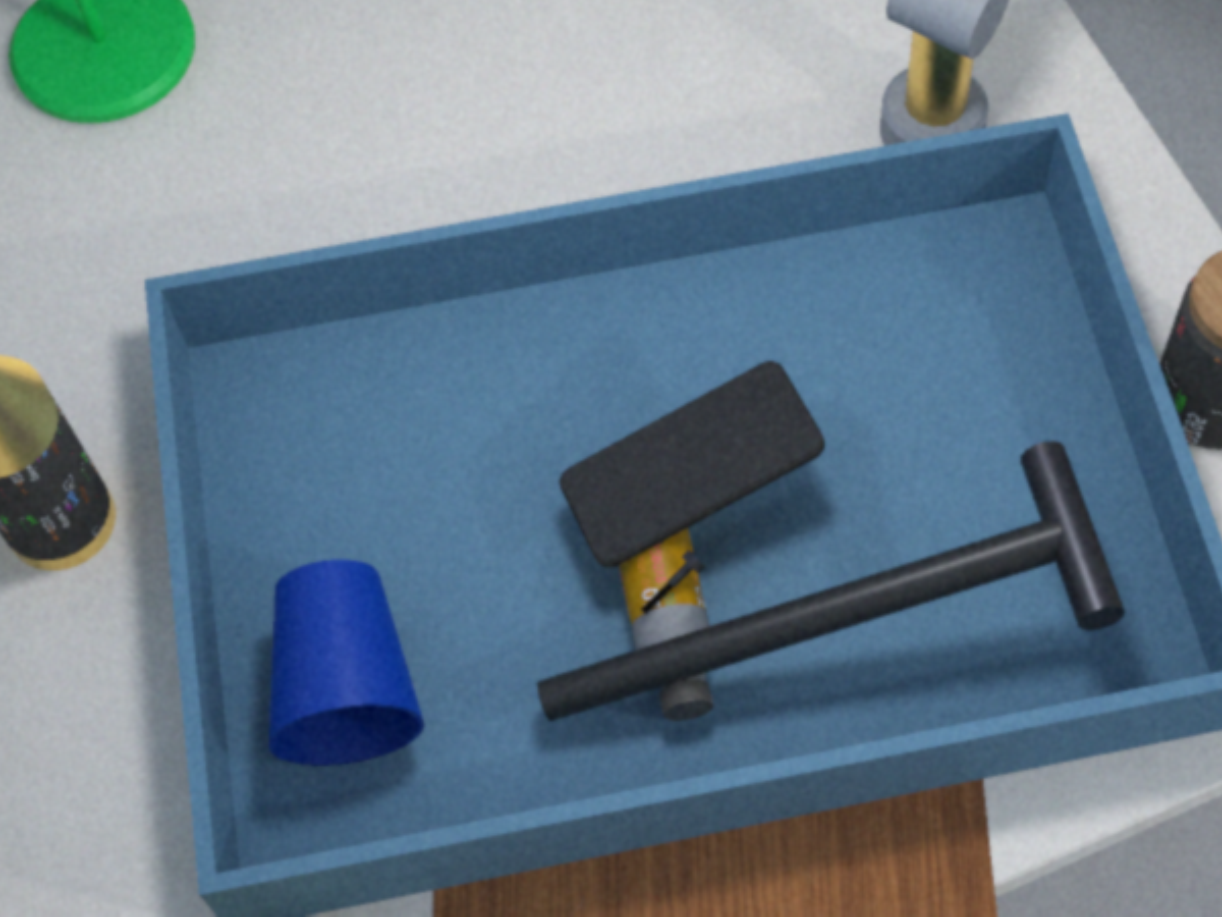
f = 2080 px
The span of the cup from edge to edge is 7.6 centimetres.
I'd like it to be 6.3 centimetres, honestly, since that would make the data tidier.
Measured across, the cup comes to 7.6 centimetres.
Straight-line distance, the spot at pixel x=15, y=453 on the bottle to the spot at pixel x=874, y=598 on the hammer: 49.1 centimetres.
